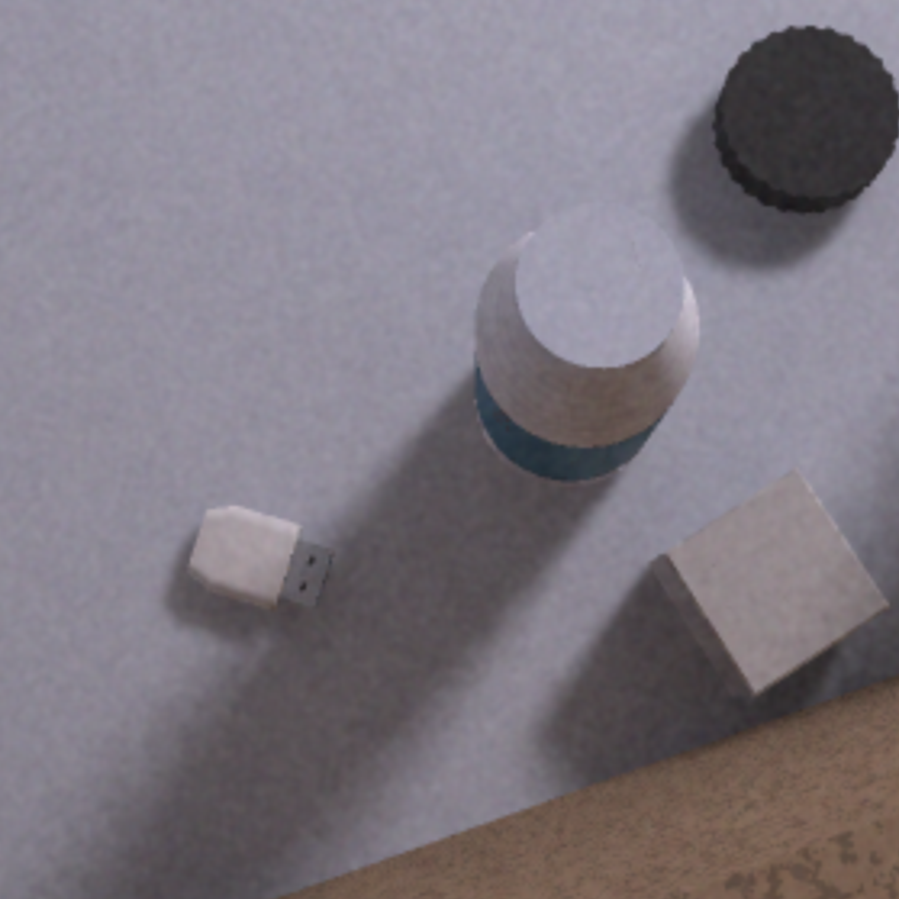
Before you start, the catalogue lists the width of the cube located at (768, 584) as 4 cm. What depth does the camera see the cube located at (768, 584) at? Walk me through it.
Real size ≈ 4.0 cm (your figure)
Edges: (693, 635), (841, 538)
Size in pixels = √((841 - 693)² + (635 - 538)²) = 177 px
Focal length ≈ 1830 px
Distance = focal length · real size / size in pixels = 1830 · 4.0 / 177 = 41.4 cm
